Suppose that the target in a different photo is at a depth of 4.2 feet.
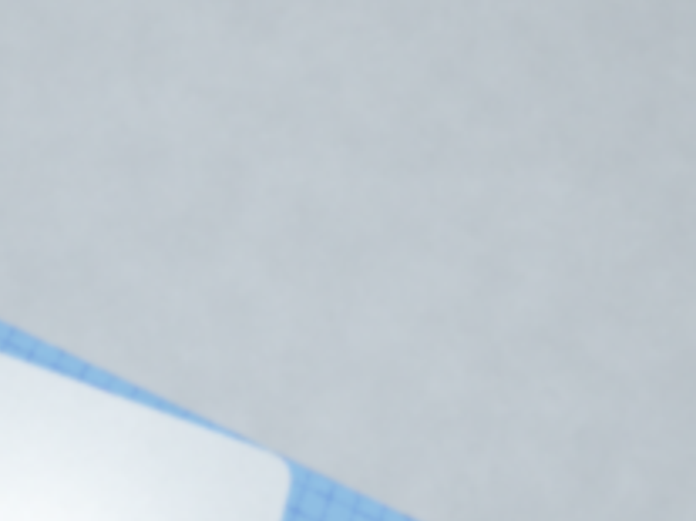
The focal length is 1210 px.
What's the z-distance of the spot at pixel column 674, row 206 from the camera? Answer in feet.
5
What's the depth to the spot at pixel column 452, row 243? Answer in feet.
4.6
